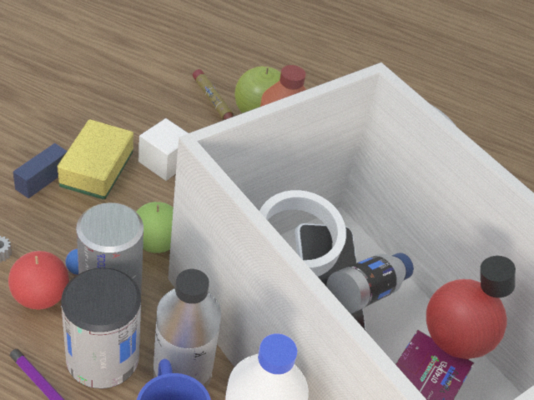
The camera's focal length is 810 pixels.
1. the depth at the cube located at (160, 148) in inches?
~39.4 in.
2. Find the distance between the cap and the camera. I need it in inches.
~29.6 in.
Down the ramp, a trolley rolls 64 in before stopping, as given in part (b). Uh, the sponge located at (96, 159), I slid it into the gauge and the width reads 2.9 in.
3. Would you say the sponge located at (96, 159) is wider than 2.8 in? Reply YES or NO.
YES.
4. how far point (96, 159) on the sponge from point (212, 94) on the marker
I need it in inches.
~9.3 in.
